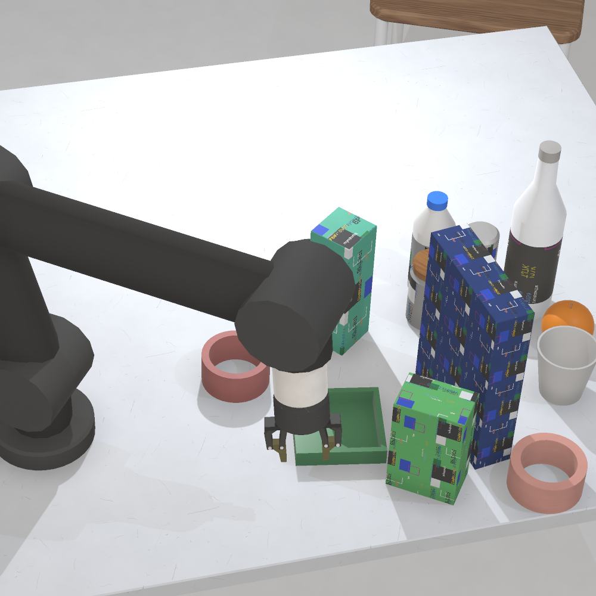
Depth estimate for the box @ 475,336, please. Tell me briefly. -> The depth of the box @ 475,336 is 2.28 m.
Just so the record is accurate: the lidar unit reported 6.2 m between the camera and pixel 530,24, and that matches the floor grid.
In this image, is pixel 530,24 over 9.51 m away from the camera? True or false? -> false
